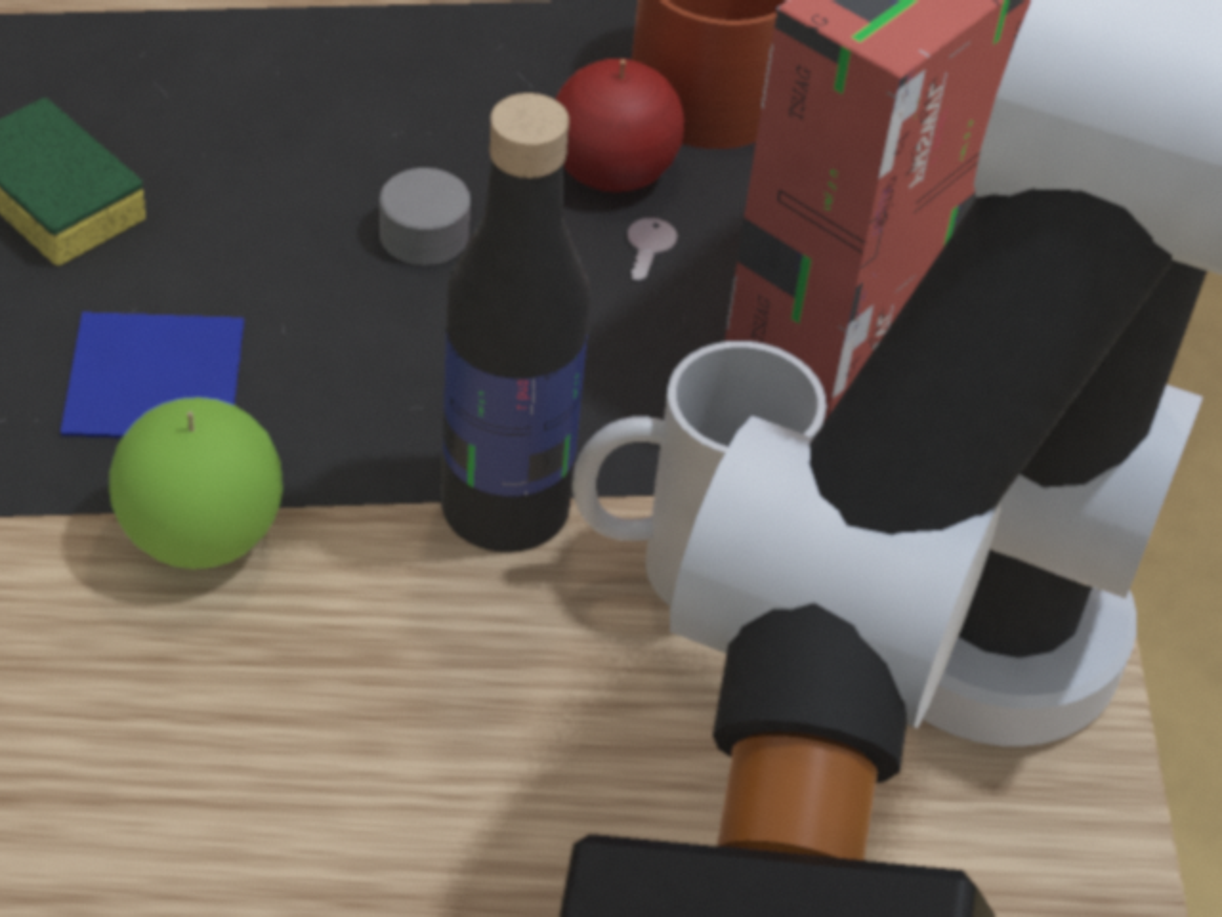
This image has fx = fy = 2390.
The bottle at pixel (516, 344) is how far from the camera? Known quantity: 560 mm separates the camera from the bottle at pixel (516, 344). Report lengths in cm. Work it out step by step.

Distance from the camera = 56.0 cm, as given
So the depth is 56.0 cm.
